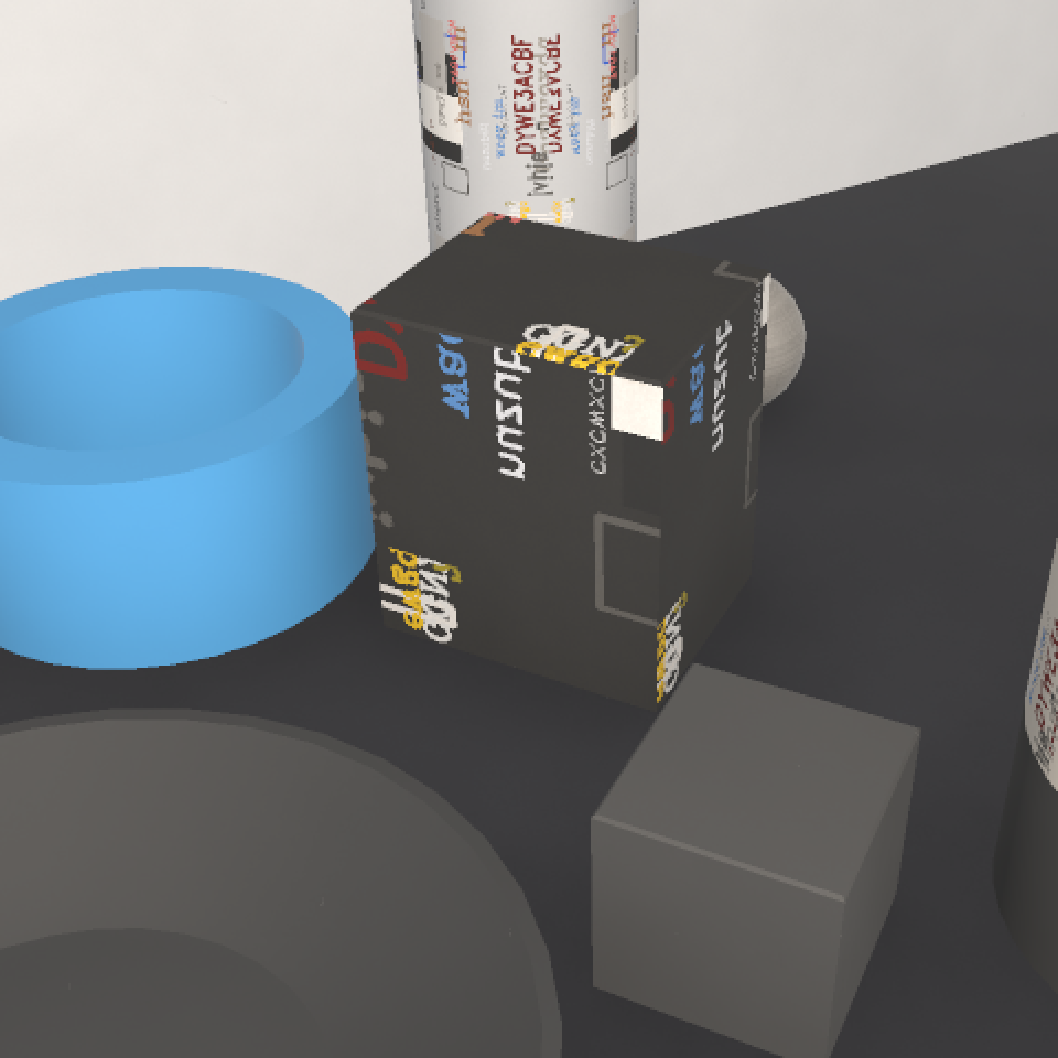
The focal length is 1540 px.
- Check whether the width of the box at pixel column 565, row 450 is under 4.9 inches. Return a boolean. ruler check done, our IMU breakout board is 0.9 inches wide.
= true
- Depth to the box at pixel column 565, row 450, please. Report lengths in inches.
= 11.8
